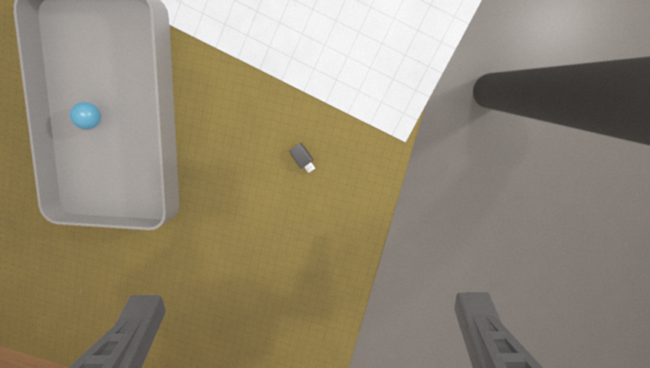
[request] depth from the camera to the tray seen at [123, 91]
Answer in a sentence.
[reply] The depth of the tray seen at [123, 91] is 43 centimeters.
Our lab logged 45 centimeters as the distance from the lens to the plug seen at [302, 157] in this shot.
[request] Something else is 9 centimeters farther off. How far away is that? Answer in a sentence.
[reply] Going by the figure you gave, it's 54 centimeters.
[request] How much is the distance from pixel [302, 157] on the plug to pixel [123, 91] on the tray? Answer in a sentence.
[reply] A straight line from pixel [302, 157] on the plug to pixel [123, 91] on the tray would be 20 centimeters long.
